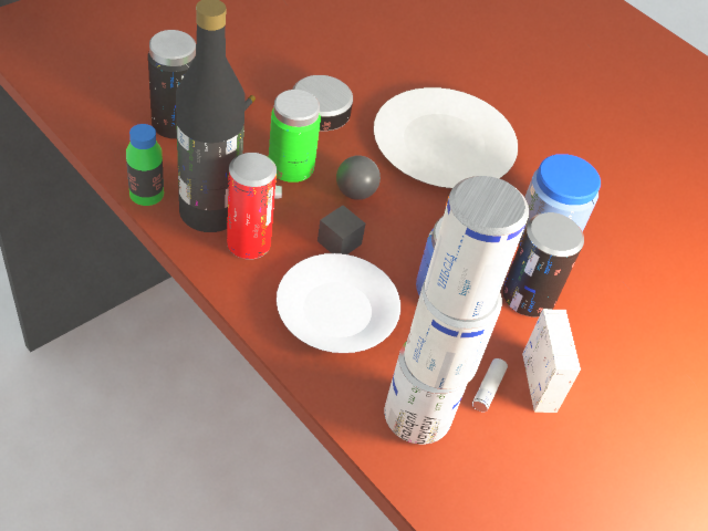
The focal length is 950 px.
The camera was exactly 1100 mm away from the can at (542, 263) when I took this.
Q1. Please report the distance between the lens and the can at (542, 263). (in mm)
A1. 1100 mm

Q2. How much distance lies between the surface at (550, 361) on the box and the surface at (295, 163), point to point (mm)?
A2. 429 mm

